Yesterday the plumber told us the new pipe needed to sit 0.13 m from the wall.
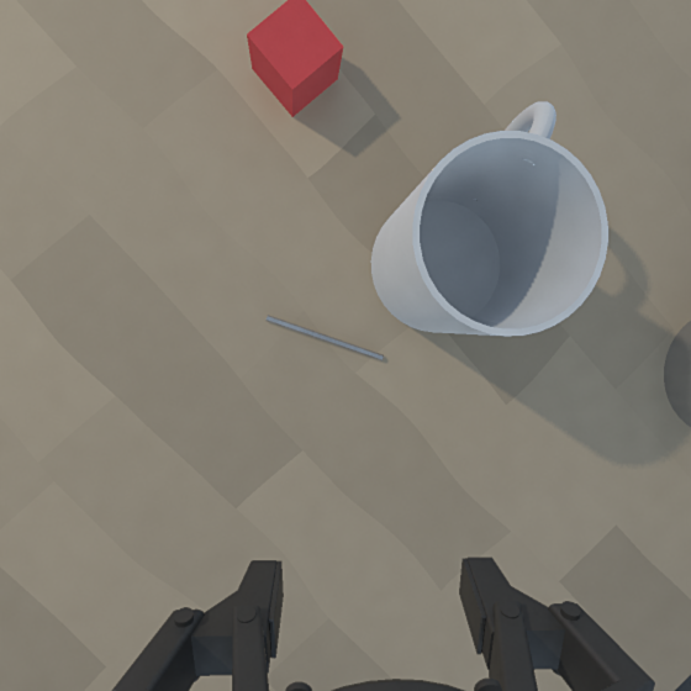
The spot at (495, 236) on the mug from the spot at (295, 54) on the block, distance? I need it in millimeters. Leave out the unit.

159

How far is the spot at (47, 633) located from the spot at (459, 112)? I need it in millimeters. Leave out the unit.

416

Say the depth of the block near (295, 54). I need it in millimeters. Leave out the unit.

276

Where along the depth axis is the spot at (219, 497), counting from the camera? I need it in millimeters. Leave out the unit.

318

